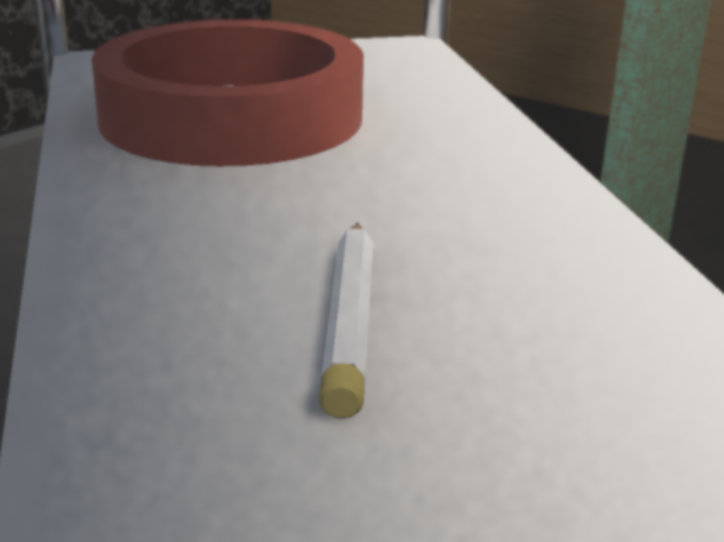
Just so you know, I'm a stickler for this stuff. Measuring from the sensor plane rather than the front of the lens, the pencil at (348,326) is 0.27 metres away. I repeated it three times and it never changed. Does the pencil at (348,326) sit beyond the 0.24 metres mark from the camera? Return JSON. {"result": true}
